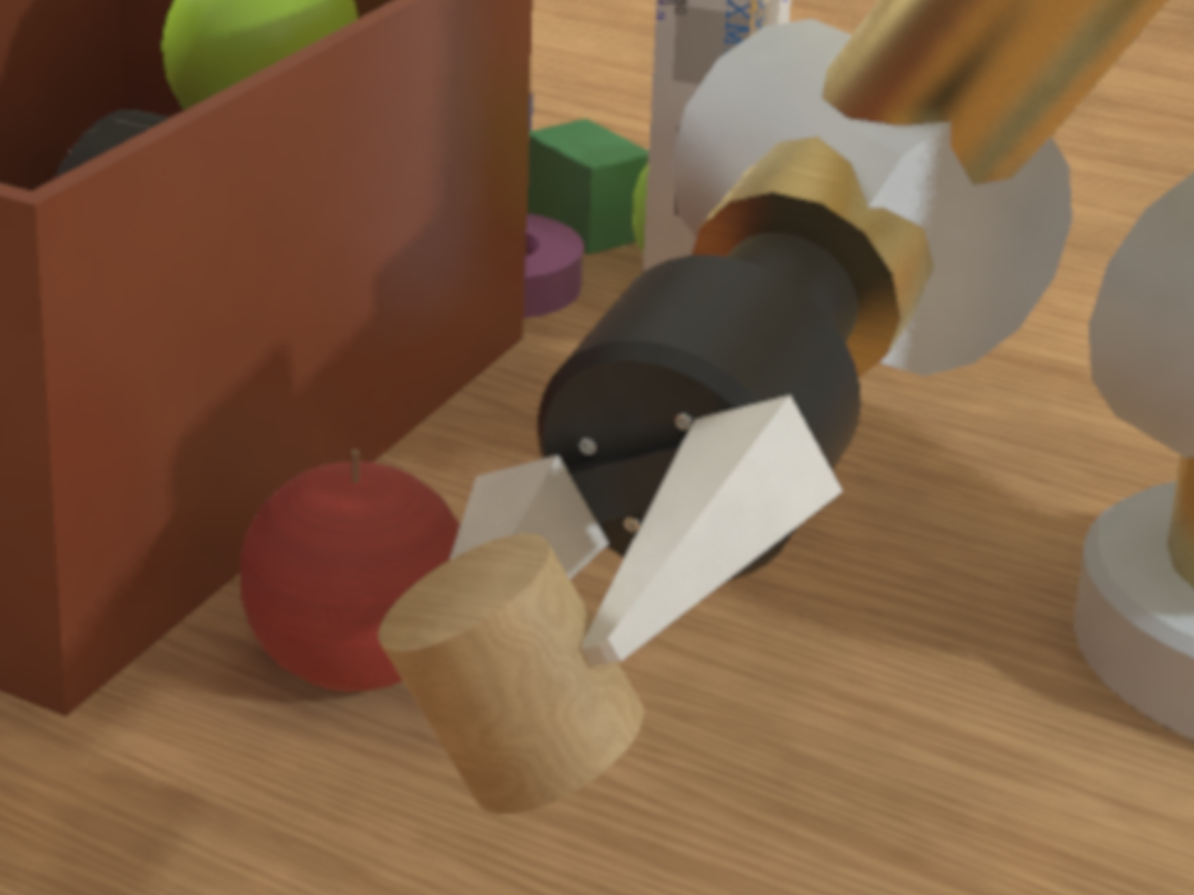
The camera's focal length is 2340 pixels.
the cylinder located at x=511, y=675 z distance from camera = 0.562 metres
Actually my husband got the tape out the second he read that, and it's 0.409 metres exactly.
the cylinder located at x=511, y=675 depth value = 0.409 metres
